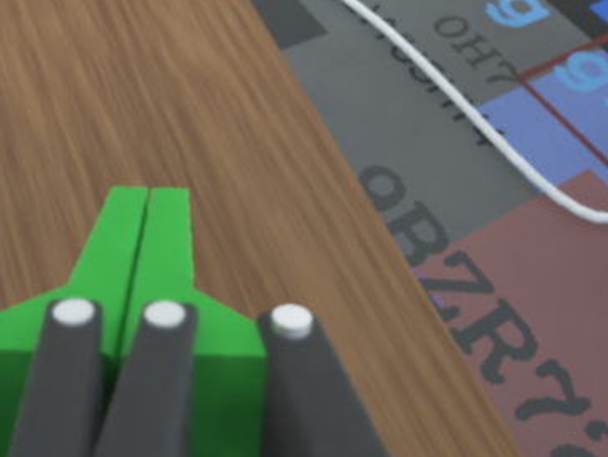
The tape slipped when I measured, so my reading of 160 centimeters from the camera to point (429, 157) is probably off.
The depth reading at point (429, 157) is 28.9 centimeters.
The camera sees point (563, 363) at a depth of 25.4 centimeters.
